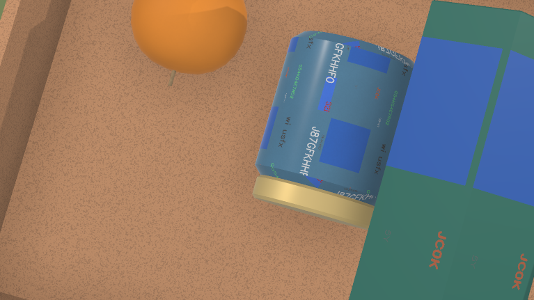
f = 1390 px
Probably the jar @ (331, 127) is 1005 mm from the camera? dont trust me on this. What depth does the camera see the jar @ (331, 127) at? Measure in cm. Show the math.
Actual span ≈ 11.0 cm
Edge pixels: (307, 213), (355, 39)
Span in the image = sqrt((355 - 307)^2 + (213 - 39)^2) = 180 px
Distance = focal length * actual span / span in the image = 1390 * 11.0 / 180 = 84.9 cm
